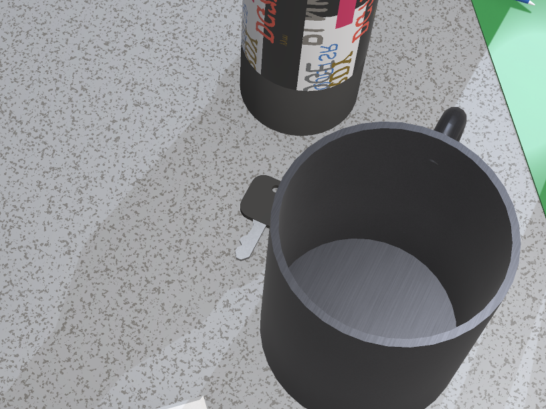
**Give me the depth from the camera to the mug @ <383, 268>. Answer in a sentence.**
Relative to the camera, the mug @ <383, 268> sits at a depth of 47.3 centimeters.

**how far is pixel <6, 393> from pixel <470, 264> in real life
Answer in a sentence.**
The distance from pixel <470, 264> to pixel <6, 393> is 20.5 centimeters.

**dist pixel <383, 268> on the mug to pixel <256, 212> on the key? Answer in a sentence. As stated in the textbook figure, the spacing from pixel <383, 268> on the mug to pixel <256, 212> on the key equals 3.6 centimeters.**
The straight-line distance between pixel <383, 268> on the mug and pixel <256, 212> on the key is 3.6 centimeters.

